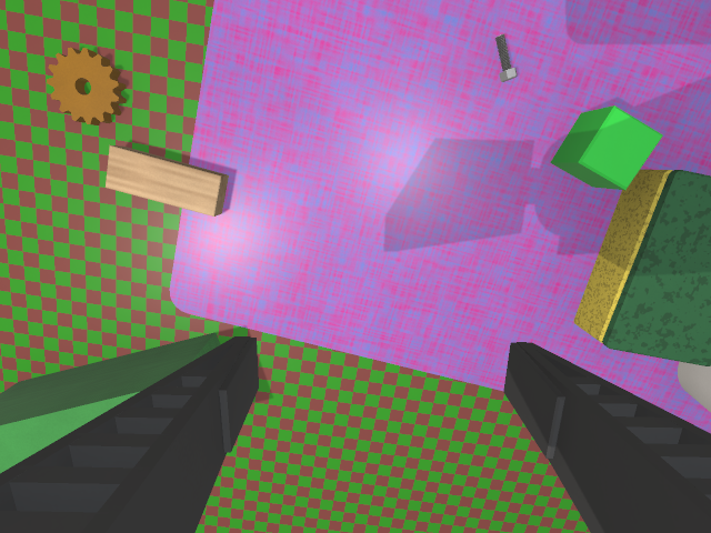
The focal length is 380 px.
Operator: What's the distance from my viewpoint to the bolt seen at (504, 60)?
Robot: Close to 19.8cm.
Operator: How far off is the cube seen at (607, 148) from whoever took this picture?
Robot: Its depth is about 18.7cm.
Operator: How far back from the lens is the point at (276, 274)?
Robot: It's about 23.4cm away.
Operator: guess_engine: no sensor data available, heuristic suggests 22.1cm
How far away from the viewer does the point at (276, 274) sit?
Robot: Looks like 23.4cm.
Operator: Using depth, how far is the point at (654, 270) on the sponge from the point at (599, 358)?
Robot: Straight line: 7.9cm.
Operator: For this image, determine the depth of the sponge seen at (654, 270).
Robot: Roughly 19.7cm.
